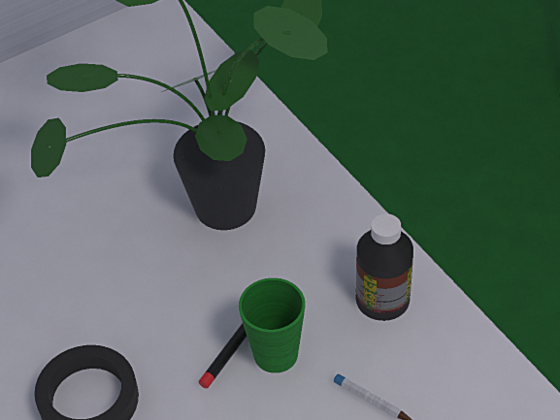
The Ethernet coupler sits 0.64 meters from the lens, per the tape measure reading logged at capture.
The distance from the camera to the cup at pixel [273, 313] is 1.23 meters.
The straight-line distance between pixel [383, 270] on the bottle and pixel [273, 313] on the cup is 0.13 meters.
